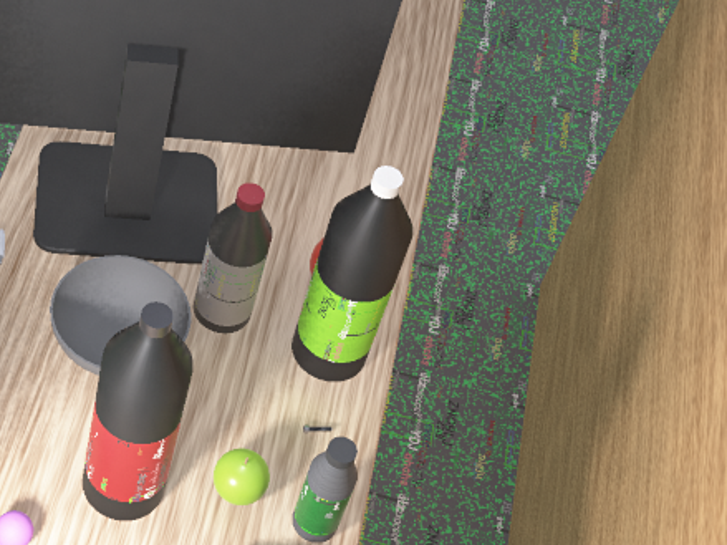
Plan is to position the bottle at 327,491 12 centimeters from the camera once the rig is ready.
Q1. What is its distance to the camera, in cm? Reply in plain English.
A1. Close to 167 centimeters.

